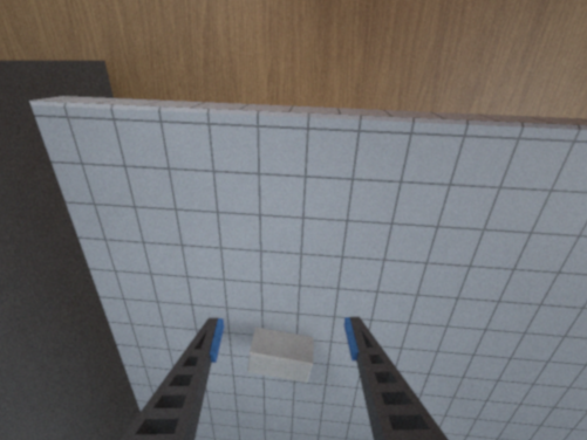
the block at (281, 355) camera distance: 22.4 centimeters
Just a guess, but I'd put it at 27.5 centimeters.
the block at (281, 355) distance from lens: 22.4 centimeters
